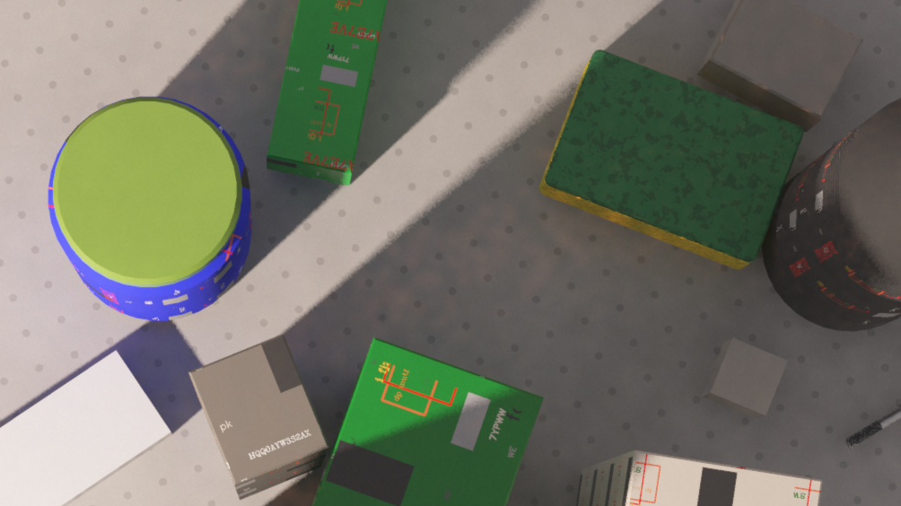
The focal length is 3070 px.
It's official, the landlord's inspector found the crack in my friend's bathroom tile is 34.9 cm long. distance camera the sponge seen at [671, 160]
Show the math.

Physical size ~ 6.7 cm
Edge pixels: (643, 233), (699, 87)
Size in the image = sqrt((699 - 643)**2 + (233 - 87)**2) = 156 px
Distance from the camera = focal length * physical size / size in the image = 3070 * 6.7 / 156 = 131.9 cm
